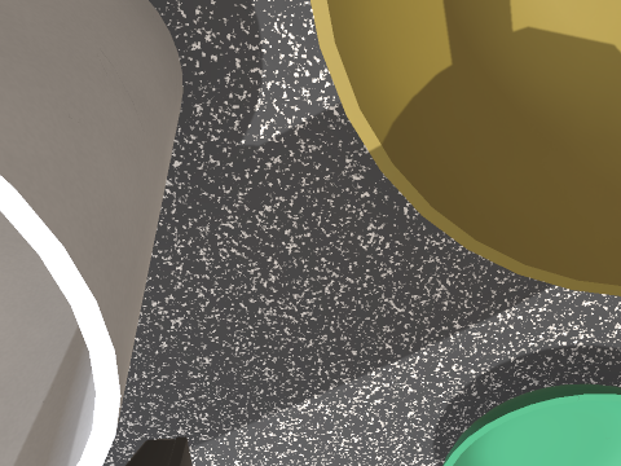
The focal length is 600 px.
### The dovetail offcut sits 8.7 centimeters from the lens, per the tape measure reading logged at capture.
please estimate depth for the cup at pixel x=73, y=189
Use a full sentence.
The z-distance from the camera to the cup at pixel x=73, y=189 is 7 centimeters.

